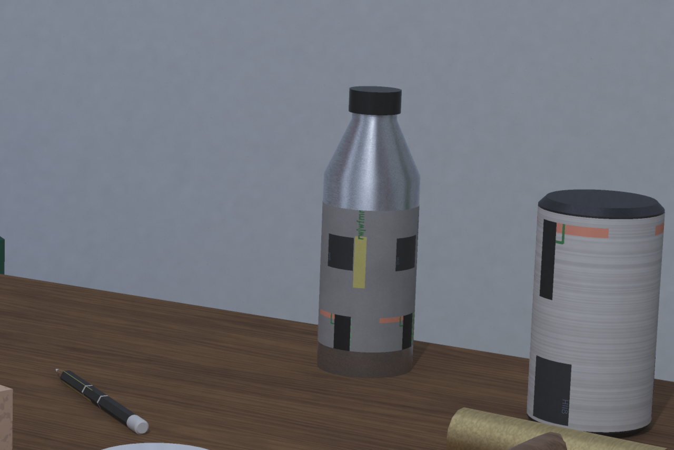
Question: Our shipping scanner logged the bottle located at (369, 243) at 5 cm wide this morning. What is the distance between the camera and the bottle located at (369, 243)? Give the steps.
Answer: Physical size ≈ 5.0 cm (as stated)
Edges: (322, 230), (417, 233)
Size in the image = √((417 − 322)² + (233 − 230)²) = 95 px
Focal length ≈ 2120 px
Depth = focal length × physical size ÷ size in the image = 2120 × 5.0 ÷ 95 = 111.6 cm
